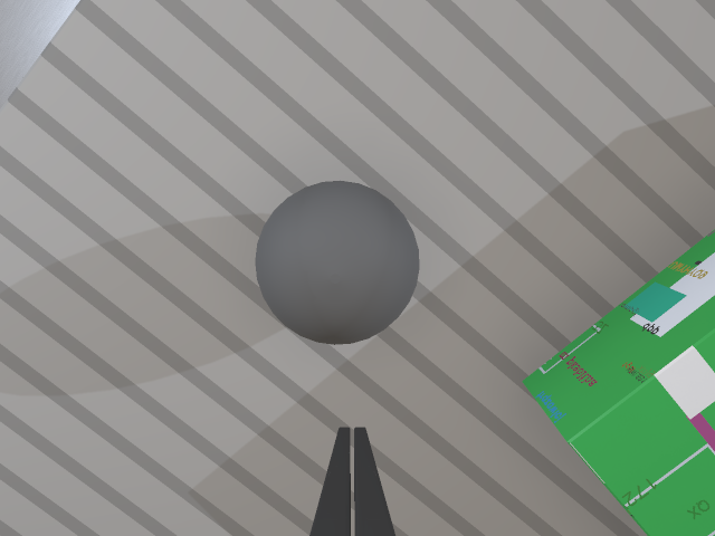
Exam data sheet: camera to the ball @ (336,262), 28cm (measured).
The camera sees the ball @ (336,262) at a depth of 28cm.
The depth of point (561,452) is 39cm.
